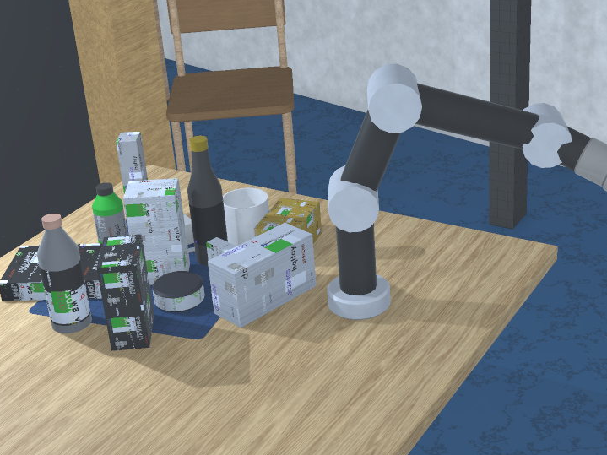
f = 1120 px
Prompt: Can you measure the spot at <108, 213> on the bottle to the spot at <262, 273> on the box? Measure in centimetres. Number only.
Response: 39

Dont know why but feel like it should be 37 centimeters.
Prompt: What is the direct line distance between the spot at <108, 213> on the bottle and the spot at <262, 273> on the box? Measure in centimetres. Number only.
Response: 39

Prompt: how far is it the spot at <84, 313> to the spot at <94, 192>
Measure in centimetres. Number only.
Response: 73

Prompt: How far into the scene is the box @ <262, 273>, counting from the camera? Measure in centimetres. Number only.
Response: 178

